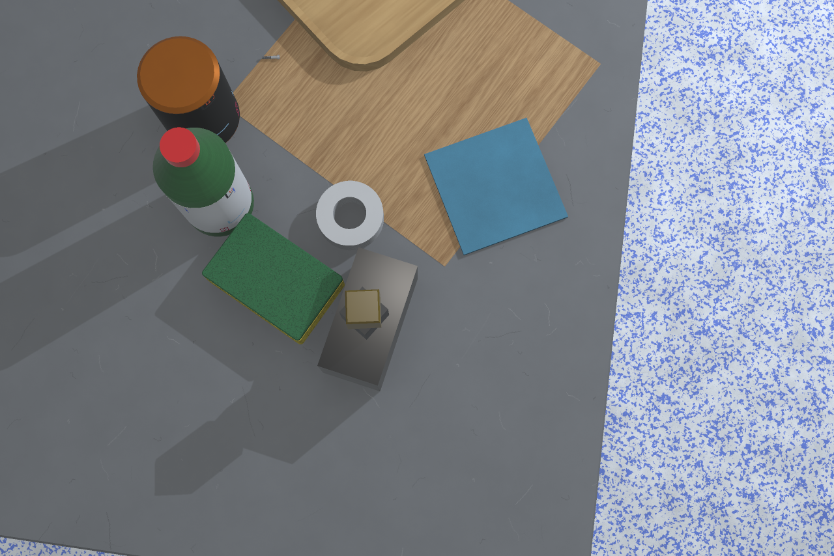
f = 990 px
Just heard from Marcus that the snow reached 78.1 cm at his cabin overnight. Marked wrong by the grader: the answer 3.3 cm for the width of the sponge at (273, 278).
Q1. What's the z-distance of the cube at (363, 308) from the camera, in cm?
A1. approximately 83.2 cm

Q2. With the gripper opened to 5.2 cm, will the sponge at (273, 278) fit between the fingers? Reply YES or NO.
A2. NO

